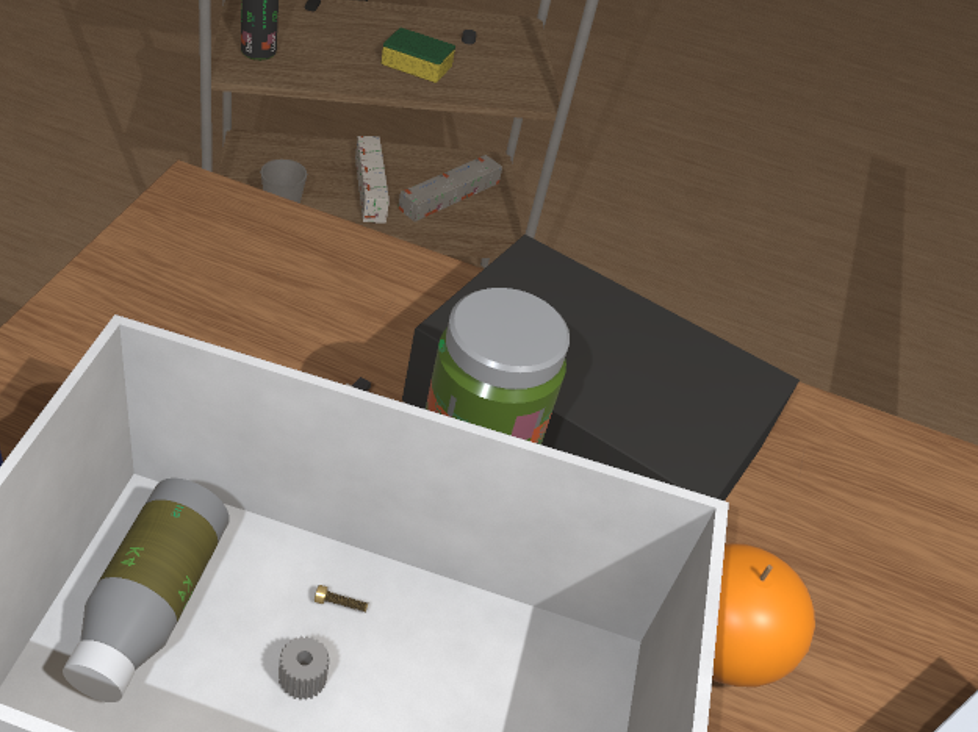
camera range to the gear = 498 mm.
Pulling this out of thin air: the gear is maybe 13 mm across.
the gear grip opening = 23 mm.
